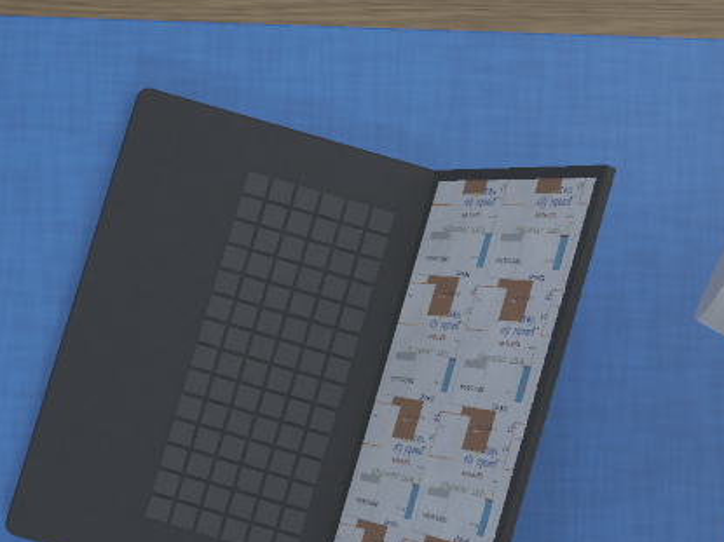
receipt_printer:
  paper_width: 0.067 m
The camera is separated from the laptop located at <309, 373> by 1.6 m.
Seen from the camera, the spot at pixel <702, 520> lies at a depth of 1.6 m.
